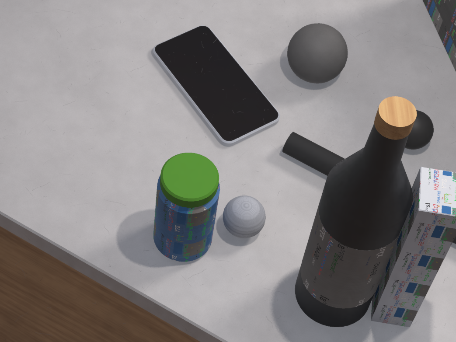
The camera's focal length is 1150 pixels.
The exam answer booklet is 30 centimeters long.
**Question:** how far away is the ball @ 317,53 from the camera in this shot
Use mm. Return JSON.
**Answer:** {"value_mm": 1250}

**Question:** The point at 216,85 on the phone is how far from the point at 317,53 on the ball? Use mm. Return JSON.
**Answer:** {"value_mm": 118}

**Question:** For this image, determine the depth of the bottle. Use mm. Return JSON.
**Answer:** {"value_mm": 976}

